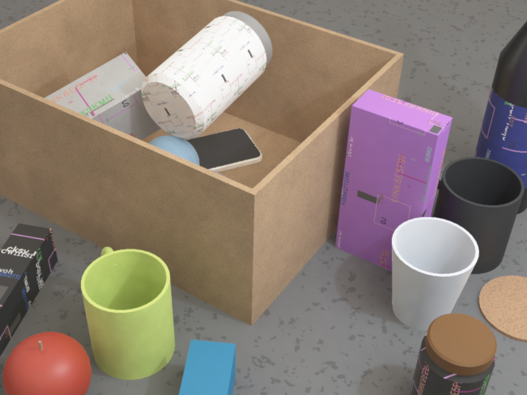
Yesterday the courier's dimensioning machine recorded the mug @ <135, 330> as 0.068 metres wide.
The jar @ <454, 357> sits 0.559 metres from the camera.
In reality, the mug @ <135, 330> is 0.068 metres wide.
